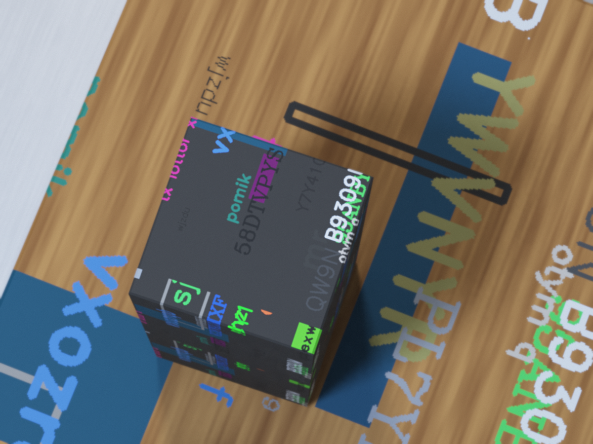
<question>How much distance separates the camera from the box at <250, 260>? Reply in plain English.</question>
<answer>The box at <250, 260> sits 0.825 m from the camera.</answer>
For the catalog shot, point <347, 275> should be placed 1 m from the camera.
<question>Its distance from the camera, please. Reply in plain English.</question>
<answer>The distance between the lens and point <347, 275> is 0.933 m.</answer>
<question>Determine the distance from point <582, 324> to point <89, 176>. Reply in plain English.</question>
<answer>In the real scene, point <582, 324> and point <89, 176> are separated by 0.234 m, point to point.</answer>
